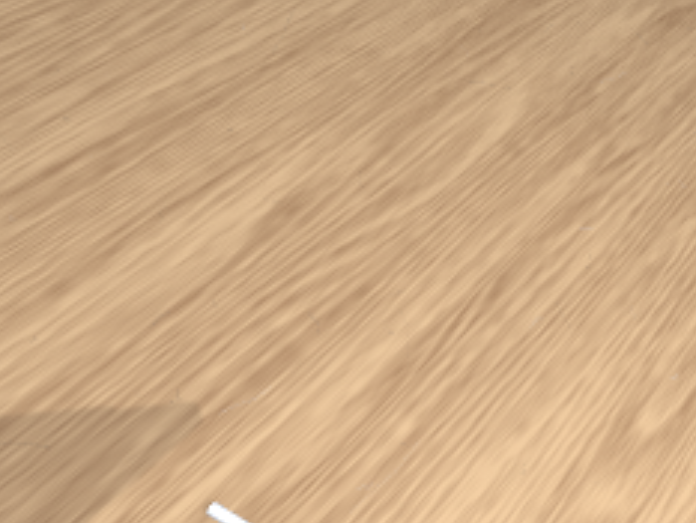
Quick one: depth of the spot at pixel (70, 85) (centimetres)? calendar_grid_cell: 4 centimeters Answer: about 44.4 cm
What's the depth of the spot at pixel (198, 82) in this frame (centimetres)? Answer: about 45.4 cm
